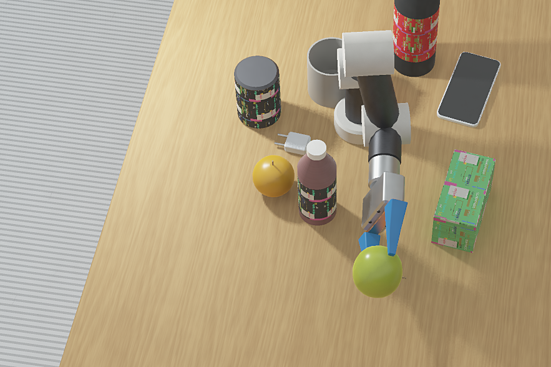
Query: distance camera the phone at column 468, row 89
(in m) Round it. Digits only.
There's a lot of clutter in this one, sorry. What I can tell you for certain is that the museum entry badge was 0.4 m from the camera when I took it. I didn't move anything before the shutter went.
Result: 2.5
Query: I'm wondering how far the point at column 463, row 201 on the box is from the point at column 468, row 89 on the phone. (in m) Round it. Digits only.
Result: 0.3
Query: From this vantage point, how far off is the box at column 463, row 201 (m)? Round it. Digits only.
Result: 2.2
